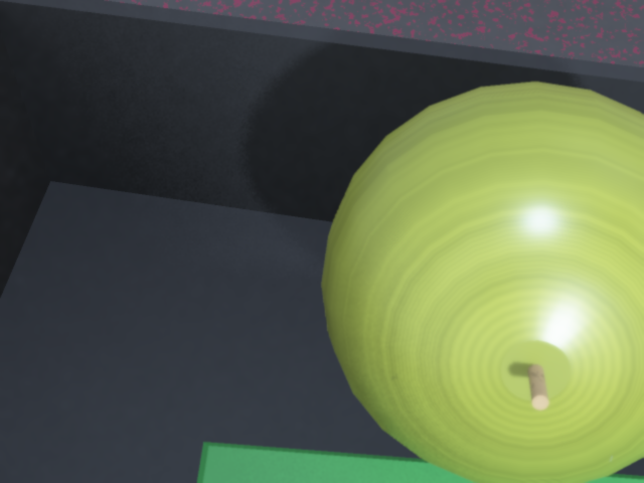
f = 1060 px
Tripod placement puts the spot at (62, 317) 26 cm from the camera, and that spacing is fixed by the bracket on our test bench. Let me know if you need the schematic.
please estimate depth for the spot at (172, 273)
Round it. 27 cm.
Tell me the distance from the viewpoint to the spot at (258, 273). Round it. 27 cm.
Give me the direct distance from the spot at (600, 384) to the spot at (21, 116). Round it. 17 cm.
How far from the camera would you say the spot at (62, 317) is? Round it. 26 cm.
